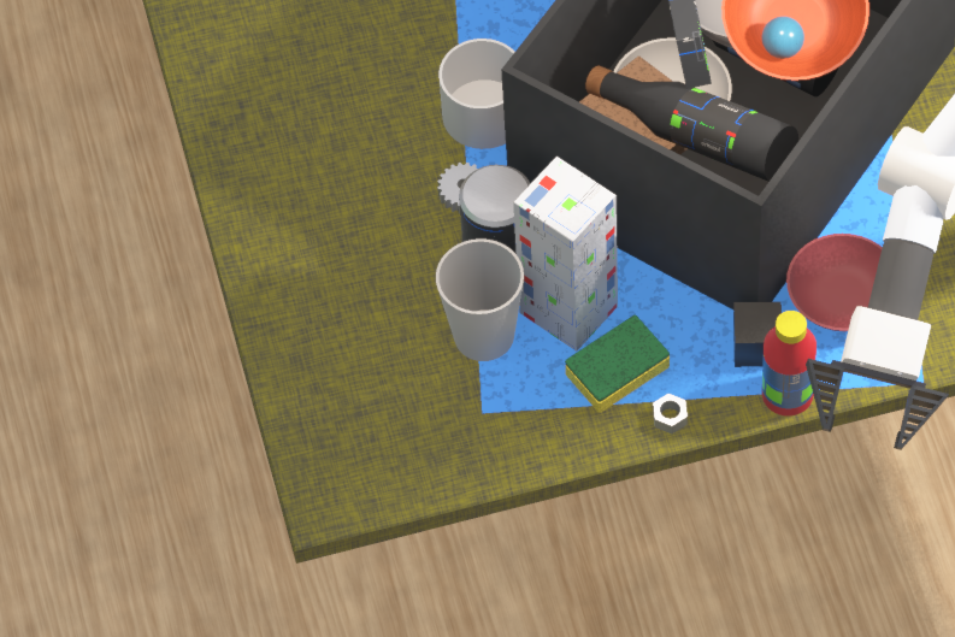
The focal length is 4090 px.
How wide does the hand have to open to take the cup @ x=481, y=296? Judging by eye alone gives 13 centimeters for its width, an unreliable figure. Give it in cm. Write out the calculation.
Depth ≈ 409.4 cm
Endpoints: (442, 299), (519, 299)
Apparent size = 519 - 442 = 77 px
Actual size = depth · apparent size / focal length = 409.4 · 77 / 4090 = 7.7 cm
